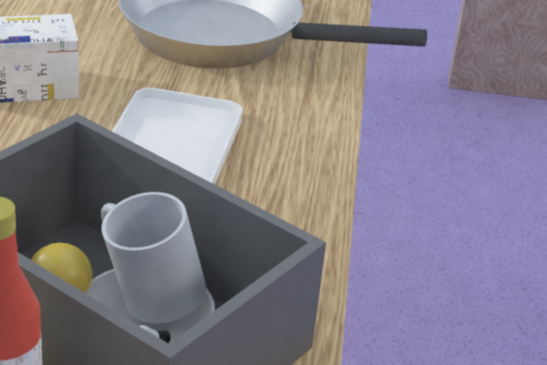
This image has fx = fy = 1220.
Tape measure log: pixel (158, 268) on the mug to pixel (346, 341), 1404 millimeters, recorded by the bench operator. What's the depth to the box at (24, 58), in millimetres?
1623 millimeters
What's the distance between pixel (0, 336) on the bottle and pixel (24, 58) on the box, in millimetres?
669 millimeters
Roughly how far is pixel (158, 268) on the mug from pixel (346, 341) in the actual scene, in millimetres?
1404 millimeters
